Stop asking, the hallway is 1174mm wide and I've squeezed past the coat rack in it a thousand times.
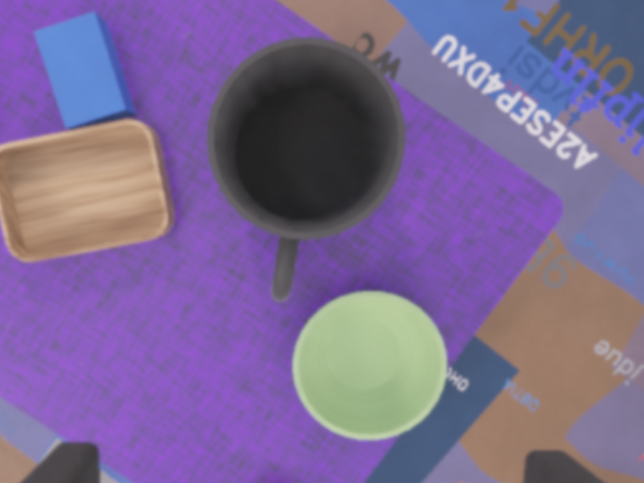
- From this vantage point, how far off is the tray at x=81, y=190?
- approx. 360mm
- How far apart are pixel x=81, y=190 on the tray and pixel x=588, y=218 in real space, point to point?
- approx. 308mm
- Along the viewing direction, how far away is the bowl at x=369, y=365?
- approx. 379mm
